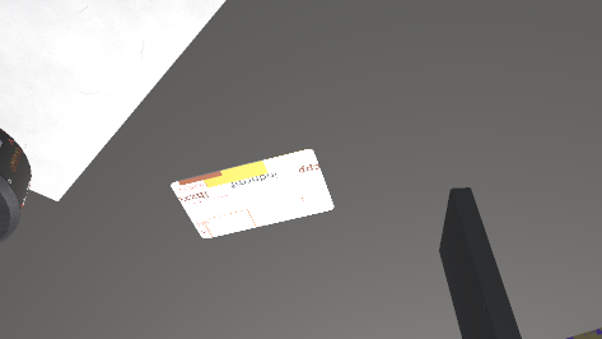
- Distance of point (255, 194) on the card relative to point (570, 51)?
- about 0.187 m
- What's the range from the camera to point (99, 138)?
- about 0.361 m
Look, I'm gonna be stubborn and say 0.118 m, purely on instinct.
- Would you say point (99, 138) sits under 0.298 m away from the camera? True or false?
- false
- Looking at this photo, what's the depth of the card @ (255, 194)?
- about 0.401 m
